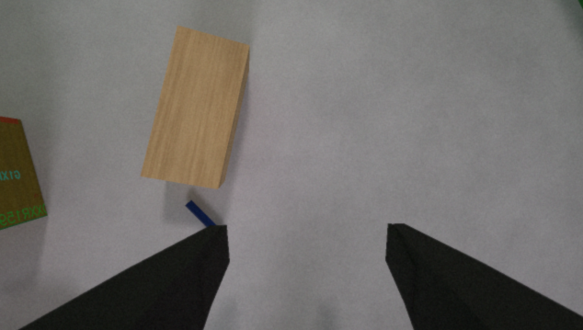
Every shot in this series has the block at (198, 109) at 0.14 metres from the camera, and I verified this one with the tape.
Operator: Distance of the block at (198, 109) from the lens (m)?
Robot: 0.14
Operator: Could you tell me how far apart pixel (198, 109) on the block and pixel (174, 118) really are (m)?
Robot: 0.012
